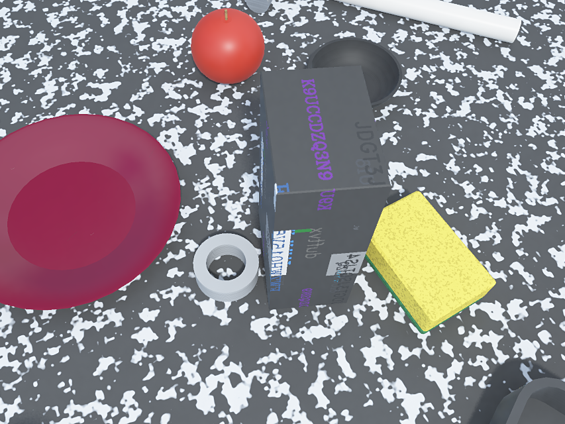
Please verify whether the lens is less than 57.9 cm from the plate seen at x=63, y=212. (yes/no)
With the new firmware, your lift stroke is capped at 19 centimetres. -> yes
